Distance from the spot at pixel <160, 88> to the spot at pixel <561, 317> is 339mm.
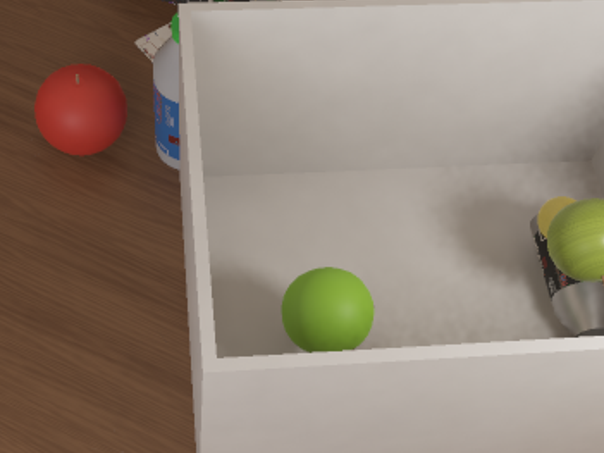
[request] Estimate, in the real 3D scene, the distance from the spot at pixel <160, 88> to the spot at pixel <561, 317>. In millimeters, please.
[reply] 339
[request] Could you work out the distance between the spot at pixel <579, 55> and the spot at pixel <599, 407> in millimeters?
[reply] 262
